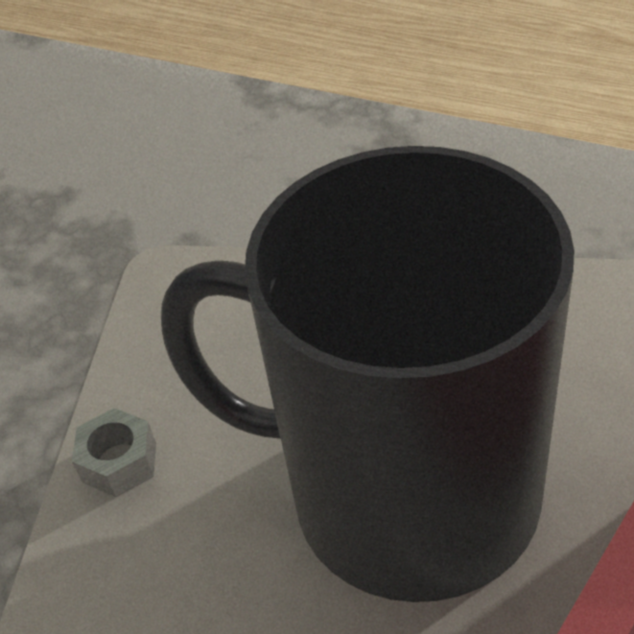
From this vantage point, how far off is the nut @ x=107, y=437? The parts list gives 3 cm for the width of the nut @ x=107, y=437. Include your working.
Actual span ≈ 3.0 cm (your figure)
Edges: (77, 472), (151, 433)
Span in the image = √((151 − 77)² + (472 − 433)²) = 84 px
Focal length ≈ 1030 px
Depth = focal length × actual span / span in the image = 1030 × 3.0 / 84 = 36.8 cm
